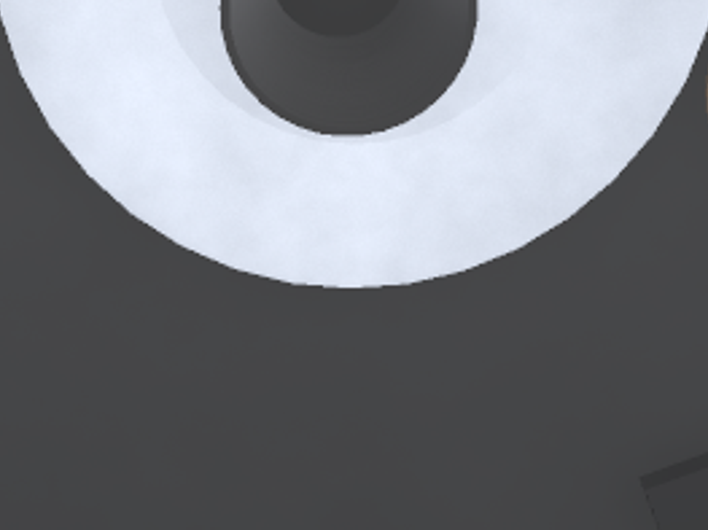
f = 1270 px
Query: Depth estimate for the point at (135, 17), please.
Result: 0.467 m
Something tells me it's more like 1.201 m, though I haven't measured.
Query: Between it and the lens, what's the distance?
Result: 0.467 m
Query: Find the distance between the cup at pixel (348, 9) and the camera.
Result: 0.469 m
